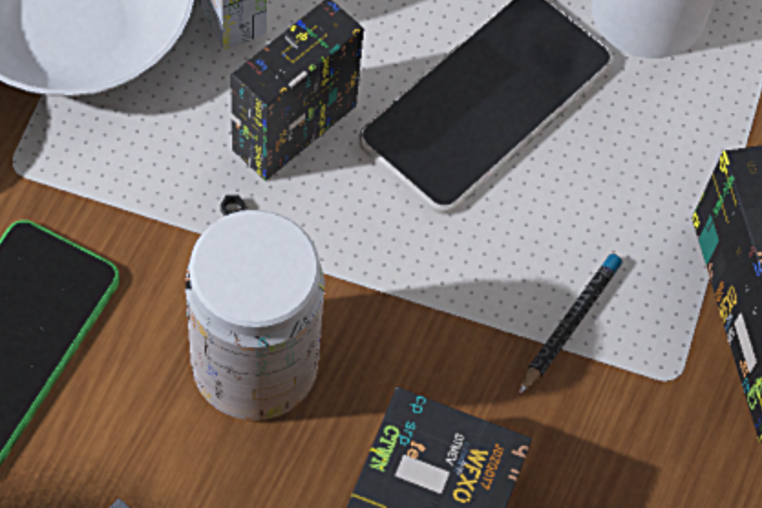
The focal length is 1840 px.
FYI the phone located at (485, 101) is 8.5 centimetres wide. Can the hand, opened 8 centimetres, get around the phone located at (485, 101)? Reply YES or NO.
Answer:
NO.
